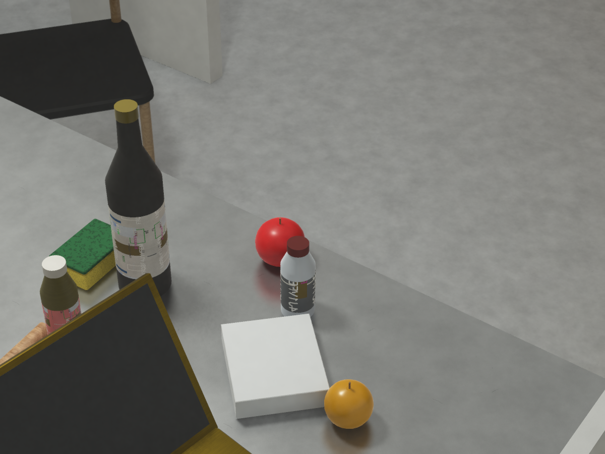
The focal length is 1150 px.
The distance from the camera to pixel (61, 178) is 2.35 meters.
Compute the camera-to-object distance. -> That's 2.35 meters.
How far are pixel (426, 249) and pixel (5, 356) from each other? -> 2.28 meters
